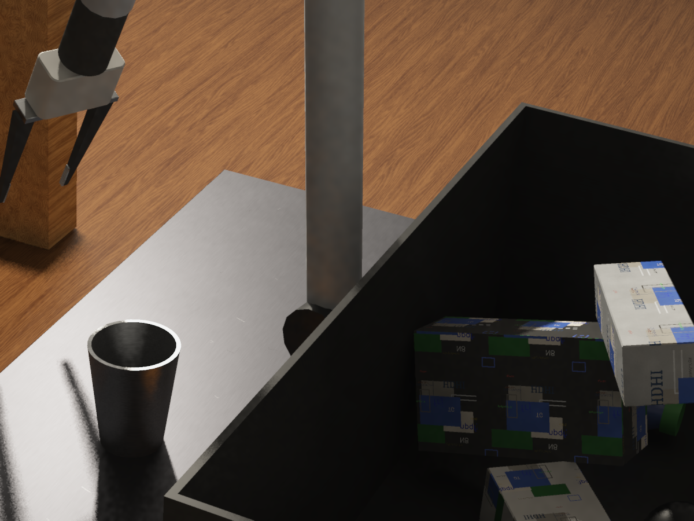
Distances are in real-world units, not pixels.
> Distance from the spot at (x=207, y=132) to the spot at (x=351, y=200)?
About 213.9 cm.
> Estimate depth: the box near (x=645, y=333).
Maybe 103.9 cm.
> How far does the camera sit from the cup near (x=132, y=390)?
It's roughly 123.5 cm from the lens.
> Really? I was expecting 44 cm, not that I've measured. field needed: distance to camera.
It's about 123.5 cm away.
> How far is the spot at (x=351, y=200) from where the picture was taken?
122.3 cm from the camera.
